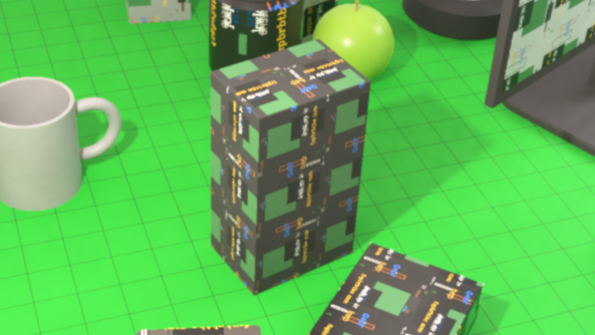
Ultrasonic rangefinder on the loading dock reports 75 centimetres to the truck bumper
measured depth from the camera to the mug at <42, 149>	81 centimetres
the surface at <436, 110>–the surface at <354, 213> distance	22 centimetres
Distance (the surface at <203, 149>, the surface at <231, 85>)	21.3 centimetres
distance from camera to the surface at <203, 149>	91.5 centimetres
